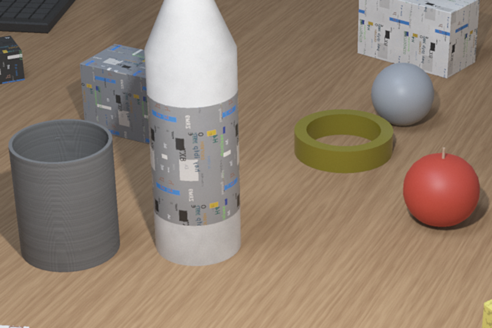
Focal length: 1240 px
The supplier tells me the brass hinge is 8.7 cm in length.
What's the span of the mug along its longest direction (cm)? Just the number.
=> 13.5
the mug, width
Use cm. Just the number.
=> 8.5
